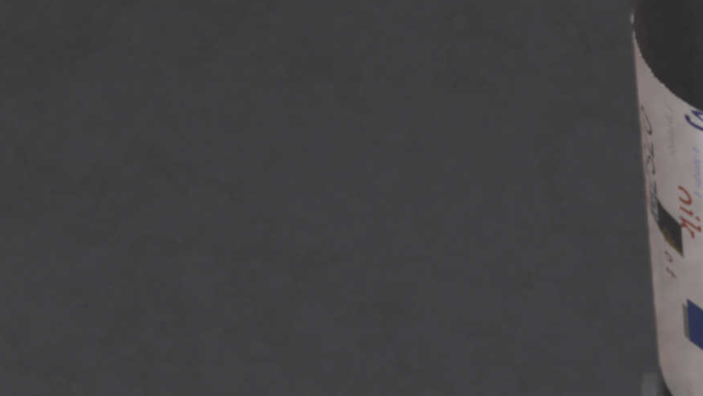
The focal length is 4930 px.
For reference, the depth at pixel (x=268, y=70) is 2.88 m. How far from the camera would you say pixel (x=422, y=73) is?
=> roughly 2.9 m
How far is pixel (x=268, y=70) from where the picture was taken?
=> 2.88 m
